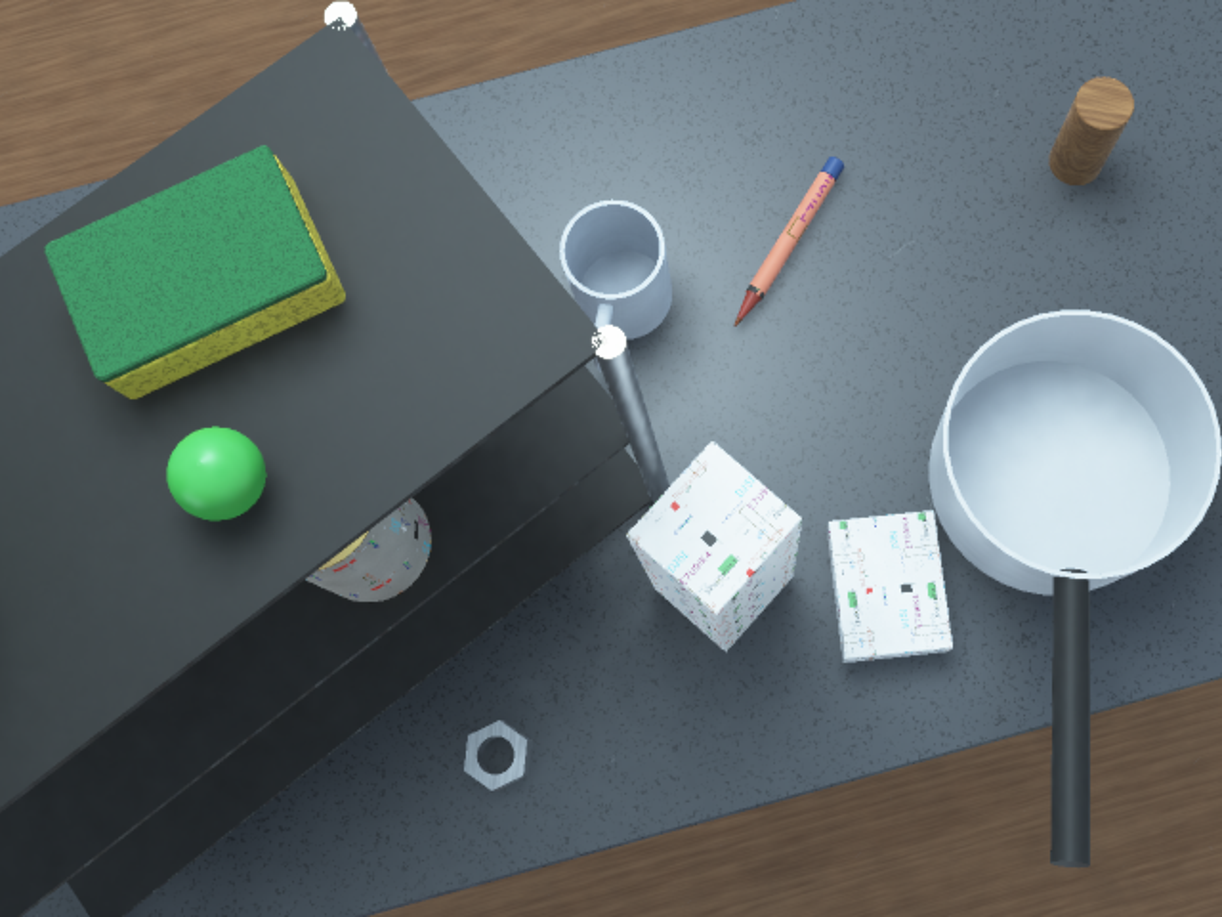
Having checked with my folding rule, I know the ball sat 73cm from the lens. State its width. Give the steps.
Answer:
Distance = 73.0 cm (given)
Edge pixels: (167, 474), (264, 474)
Apparent span = 264 - 167 = 97 px
Focal length ≈ 1400 px
True span = distance * apparent span / focal length = 73.0 * 97 / 1400 = 5.1 cm
